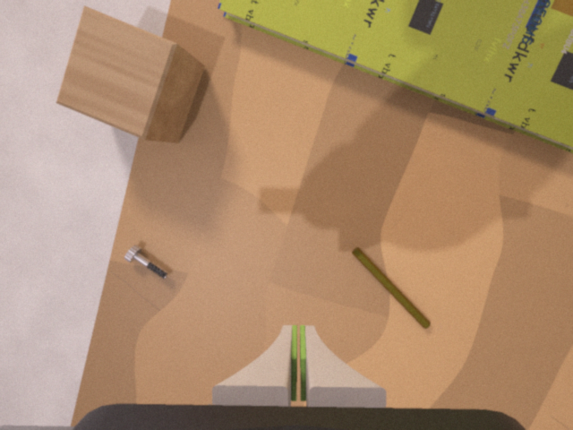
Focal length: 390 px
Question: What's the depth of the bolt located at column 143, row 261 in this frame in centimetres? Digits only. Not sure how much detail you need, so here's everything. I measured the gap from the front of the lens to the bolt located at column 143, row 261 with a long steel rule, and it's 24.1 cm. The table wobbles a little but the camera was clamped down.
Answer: 24.1

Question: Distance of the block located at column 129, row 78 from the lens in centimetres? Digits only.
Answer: 18.5

